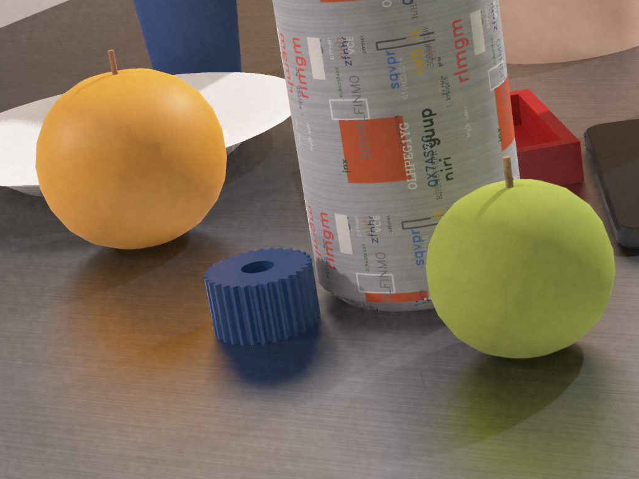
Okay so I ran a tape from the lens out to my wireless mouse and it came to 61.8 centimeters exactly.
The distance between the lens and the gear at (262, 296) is 61.3 centimeters.
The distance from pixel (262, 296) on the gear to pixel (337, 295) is 3.4 centimeters.
